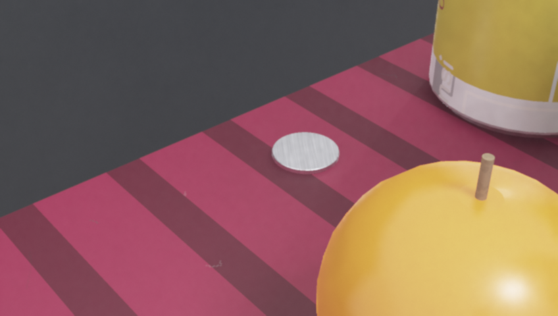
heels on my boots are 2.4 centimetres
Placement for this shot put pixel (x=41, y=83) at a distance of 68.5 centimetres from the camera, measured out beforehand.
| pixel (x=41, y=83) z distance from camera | 68.5 centimetres |
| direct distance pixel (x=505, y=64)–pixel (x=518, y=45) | 1.1 centimetres |
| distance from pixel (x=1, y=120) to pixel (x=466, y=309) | 56.6 centimetres |
